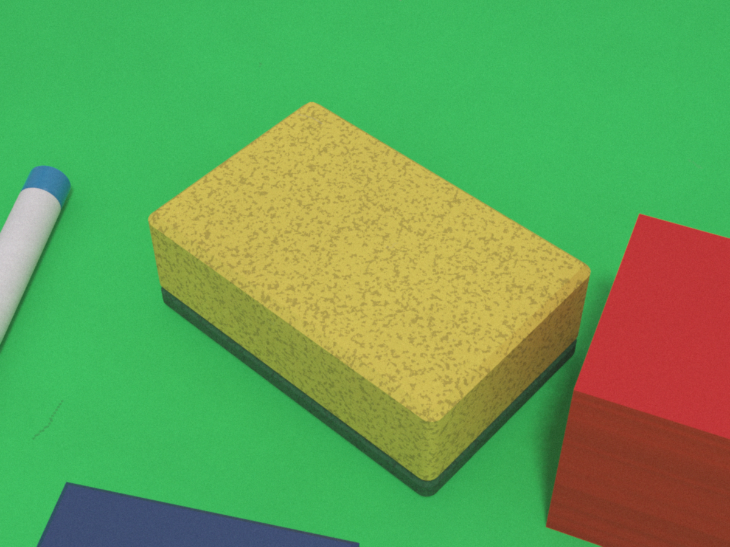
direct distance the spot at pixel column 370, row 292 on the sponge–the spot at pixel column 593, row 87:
138 millimetres
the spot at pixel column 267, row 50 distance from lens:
409 millimetres
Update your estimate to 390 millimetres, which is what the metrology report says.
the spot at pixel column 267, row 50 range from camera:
390 millimetres
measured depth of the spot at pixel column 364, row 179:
306 millimetres
